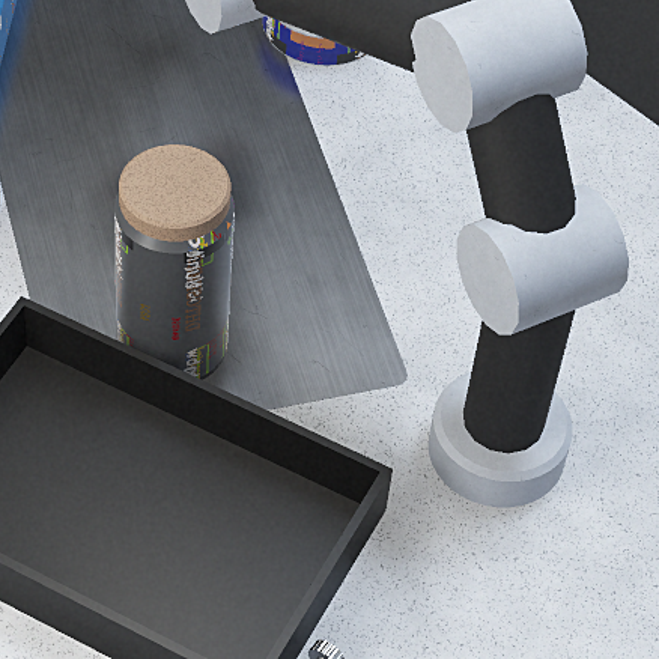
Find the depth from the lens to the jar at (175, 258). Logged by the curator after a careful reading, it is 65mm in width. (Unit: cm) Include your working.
Physical span = 6.5 cm (from the question)
Opposite edges: (116, 262), (230, 262)
Span in pixels = 230 − 116 = 114 px
Focal length ≈ 2090 px
Depth = focal length × physical span ÷ span in pixels = 2090 × 6.5 ÷ 114 = 119.2 cm
